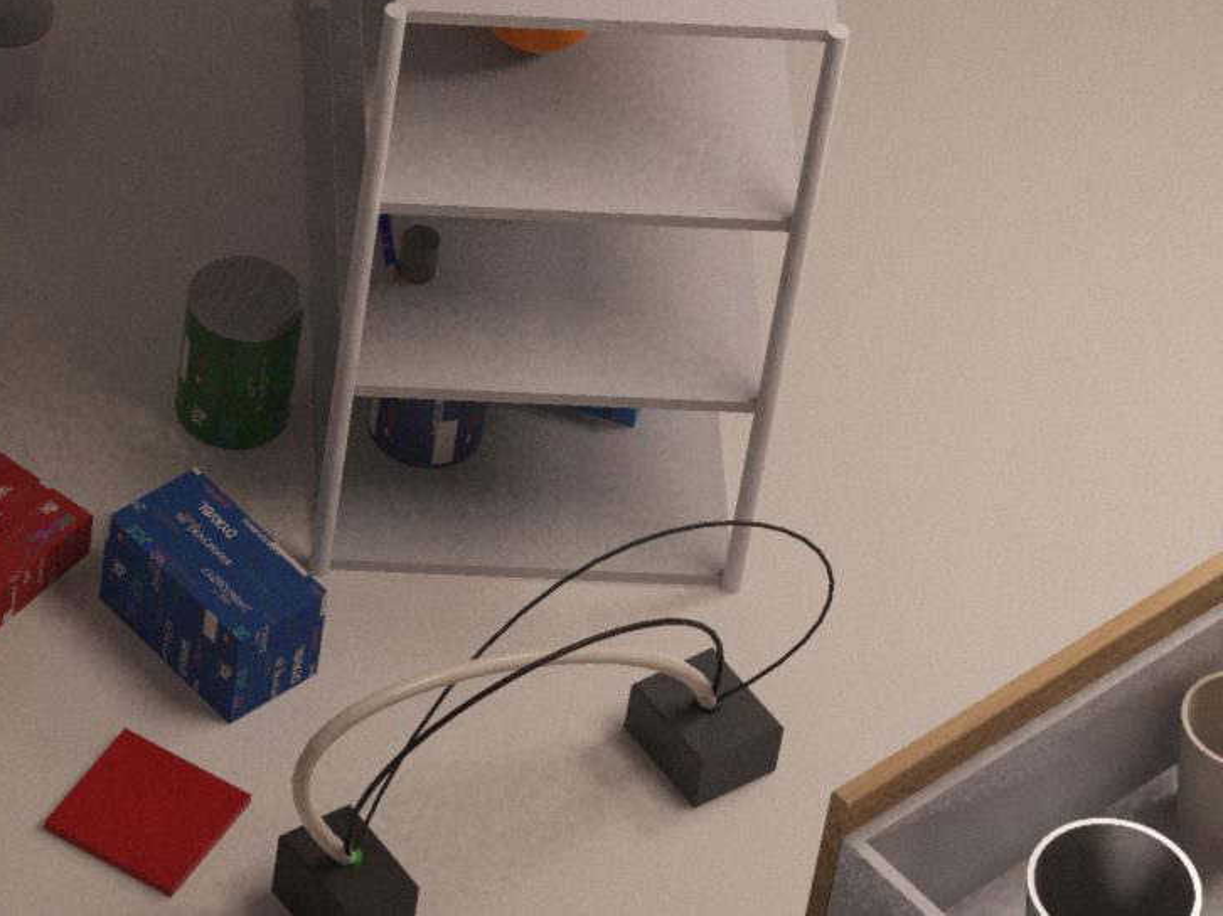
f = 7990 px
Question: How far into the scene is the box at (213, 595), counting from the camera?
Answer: 490 centimeters

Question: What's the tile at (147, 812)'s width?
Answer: 9 centimeters

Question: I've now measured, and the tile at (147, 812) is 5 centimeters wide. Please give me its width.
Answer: 5 centimeters

